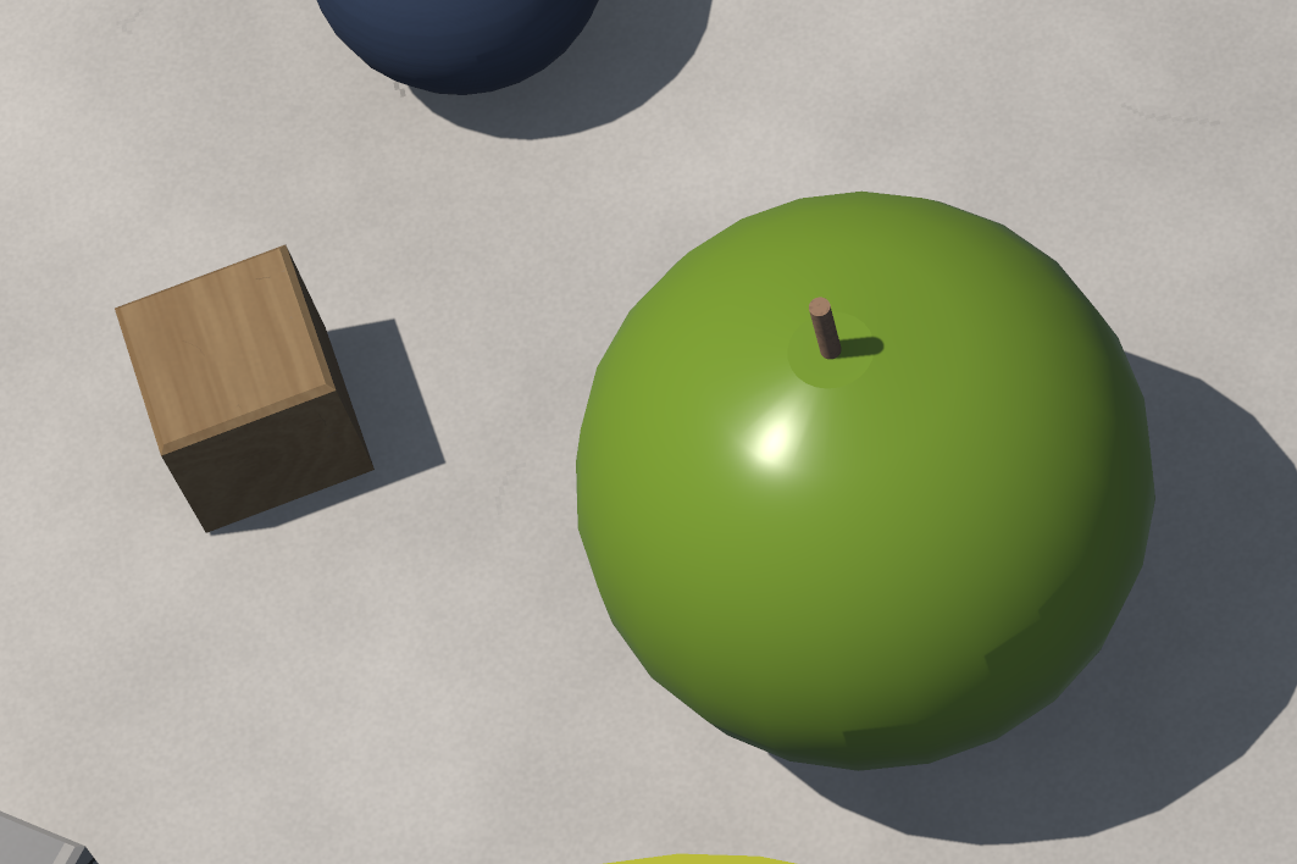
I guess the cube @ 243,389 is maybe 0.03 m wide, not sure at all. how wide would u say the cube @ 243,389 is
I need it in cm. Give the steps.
Distance from the camera ≈ 53.8 cm
Endpoints: (151, 423), (334, 355)
Size in the image = √((334 − 151)² + (423 − 355)²) = 195 px
Focal length ≈ 4120 px
Physical size = distance from the camera × size in the image / focal length = 53.8 × 195 / 4120 = 2.5 cm
